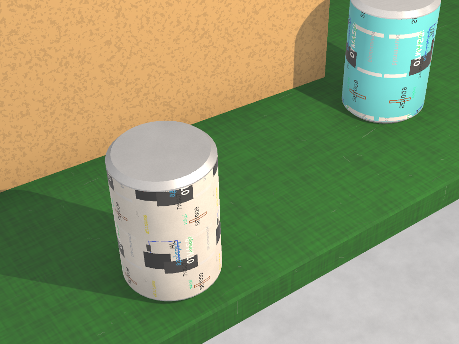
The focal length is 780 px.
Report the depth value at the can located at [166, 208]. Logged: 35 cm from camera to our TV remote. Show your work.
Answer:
True span ≈ 7.1 cm
Edge pixels: (113, 214), (219, 207)
Span in the image = √((219 − 113)² + (214 − 207)²) = 106 px
Depth = focal length × true span / span in the image = 780 × 7.1 / 106 = 52.2 cm
